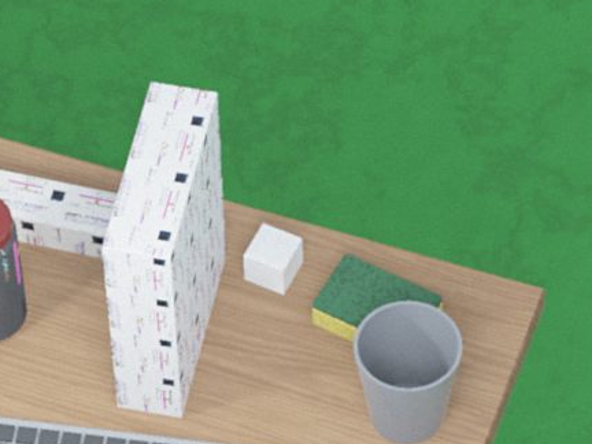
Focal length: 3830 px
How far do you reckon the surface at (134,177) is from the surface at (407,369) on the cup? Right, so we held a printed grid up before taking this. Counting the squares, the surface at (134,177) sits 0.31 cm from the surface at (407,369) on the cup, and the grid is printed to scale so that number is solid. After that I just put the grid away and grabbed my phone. 0.31 cm can't be right. It looks like about 0.31 m.
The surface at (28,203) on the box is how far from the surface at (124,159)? 1.05 m
